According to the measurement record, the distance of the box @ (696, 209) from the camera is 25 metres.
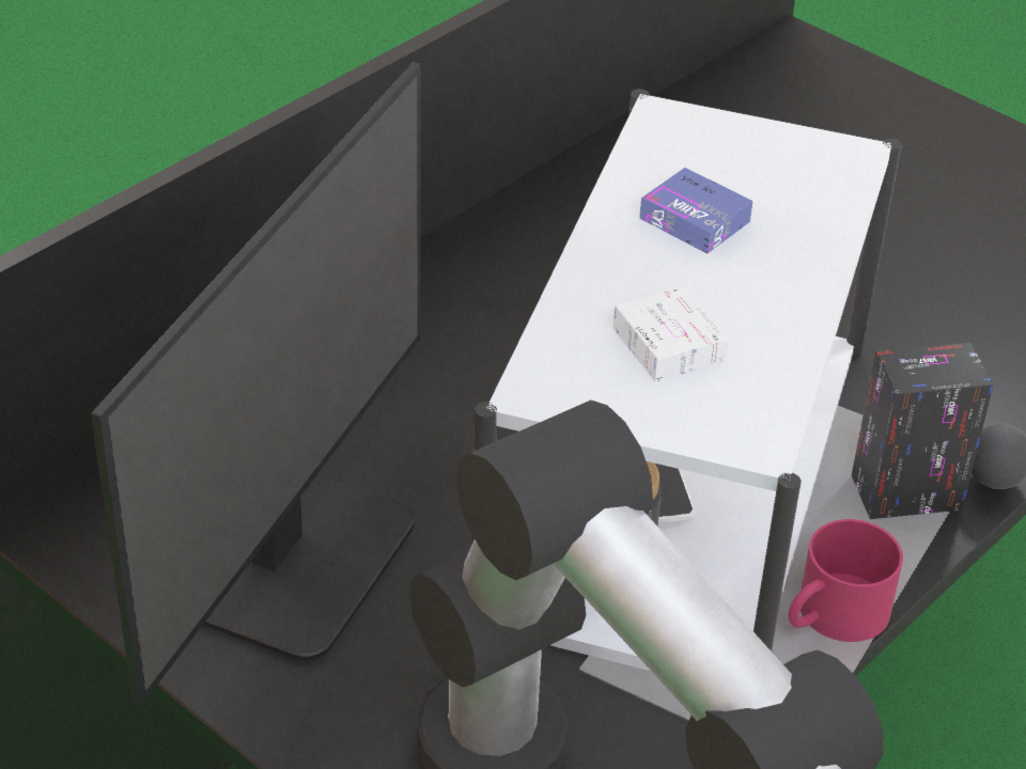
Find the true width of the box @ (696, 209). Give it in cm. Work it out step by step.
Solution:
25 metres can't be right, so I'll go by the picture.
Distance ≈ 190.5 cm
Edge pixels: (653, 189), (736, 230)
Apparent size = √((736 − 653)² + (230 − 189)²) = 93 px
Focal length ≈ 2020 px
True size = distance × apparent size / focal length = 190.5 × 93 / 2020 = 8.8 cm
